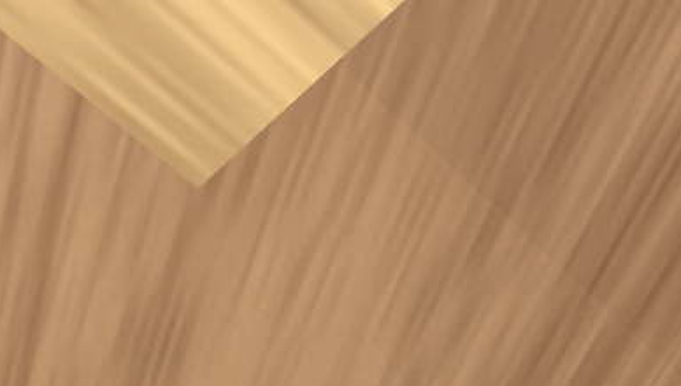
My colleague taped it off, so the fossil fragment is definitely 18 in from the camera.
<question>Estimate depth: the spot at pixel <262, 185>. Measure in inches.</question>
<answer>4.4 in.</answer>
